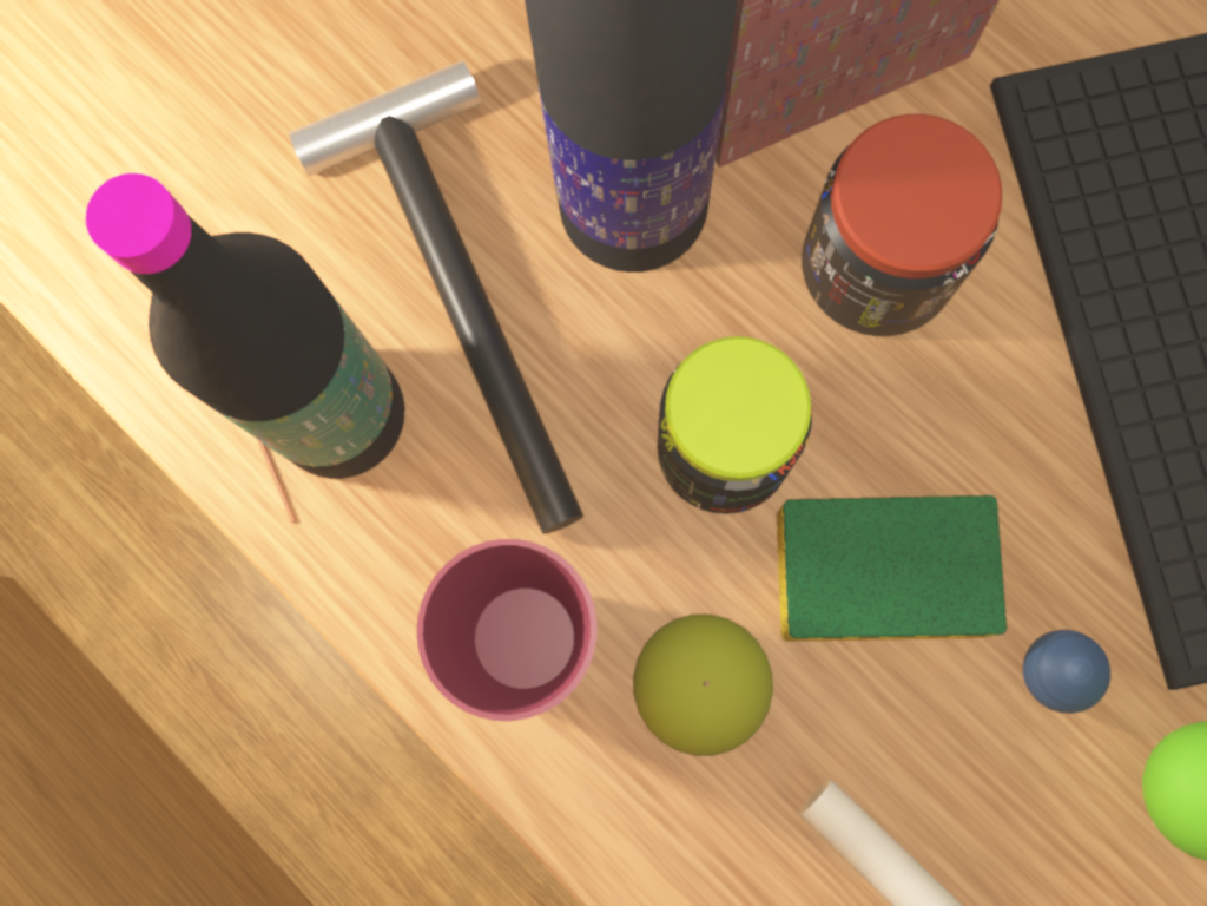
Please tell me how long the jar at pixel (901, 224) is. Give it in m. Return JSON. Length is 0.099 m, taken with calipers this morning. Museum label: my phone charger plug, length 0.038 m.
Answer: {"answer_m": 0.099}
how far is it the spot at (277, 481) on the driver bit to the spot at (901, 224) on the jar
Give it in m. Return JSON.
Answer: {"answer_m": 0.288}
